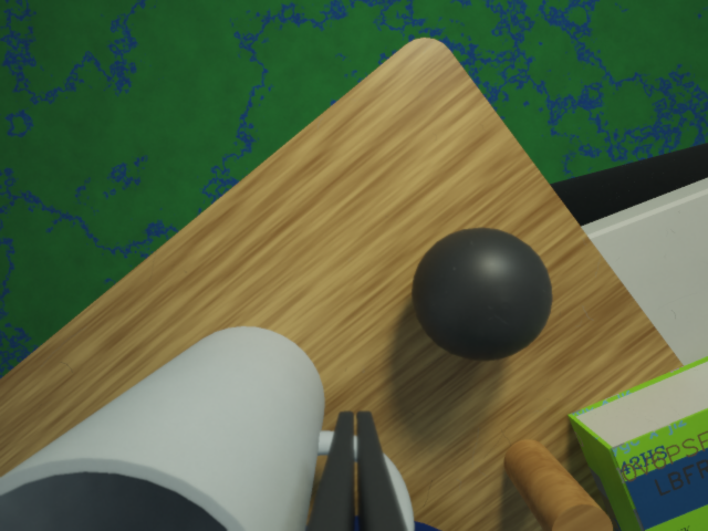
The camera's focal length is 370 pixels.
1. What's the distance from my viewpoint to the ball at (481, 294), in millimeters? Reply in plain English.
It's about 132 mm away.
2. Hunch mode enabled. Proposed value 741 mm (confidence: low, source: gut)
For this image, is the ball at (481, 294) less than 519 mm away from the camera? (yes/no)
yes
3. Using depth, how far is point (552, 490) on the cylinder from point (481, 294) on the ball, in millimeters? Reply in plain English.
Around 98 mm.
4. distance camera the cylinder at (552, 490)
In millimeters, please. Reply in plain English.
It's roughly 158 mm from the lens.
